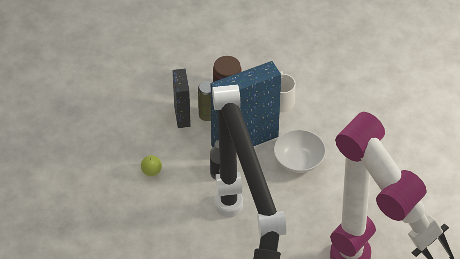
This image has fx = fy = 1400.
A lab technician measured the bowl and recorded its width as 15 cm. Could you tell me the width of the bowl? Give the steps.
Real span = 15.0 cm (as stated)
There's nothing to calculate: the width is 15.0 cm.
